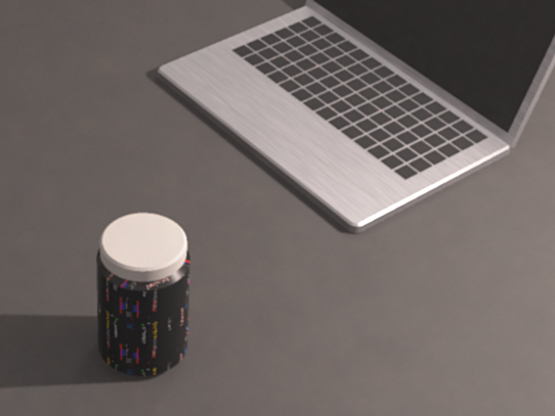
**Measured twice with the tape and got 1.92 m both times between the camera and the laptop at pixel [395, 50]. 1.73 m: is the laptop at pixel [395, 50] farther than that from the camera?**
Yes.

